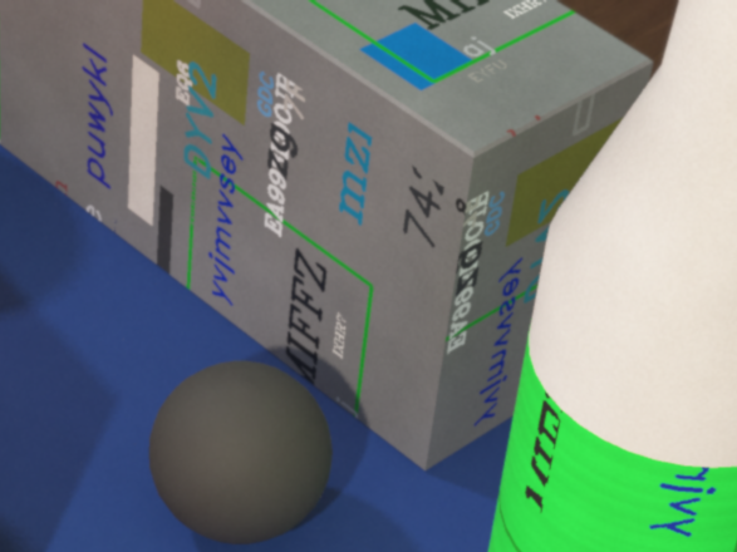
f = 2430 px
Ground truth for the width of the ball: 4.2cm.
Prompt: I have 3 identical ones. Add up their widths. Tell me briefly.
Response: It works out to 12.6cm.

